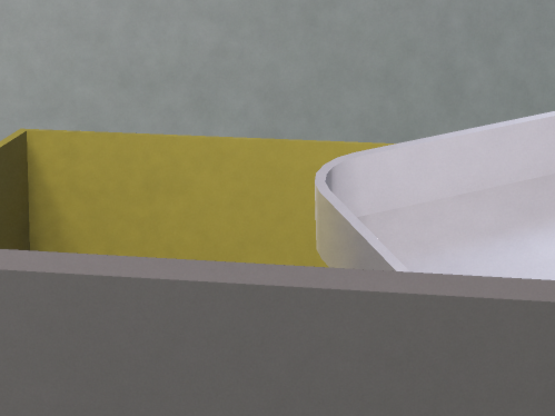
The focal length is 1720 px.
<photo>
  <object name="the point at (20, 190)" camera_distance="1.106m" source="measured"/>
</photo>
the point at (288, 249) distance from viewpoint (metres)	1.105
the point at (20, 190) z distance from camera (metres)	1.106
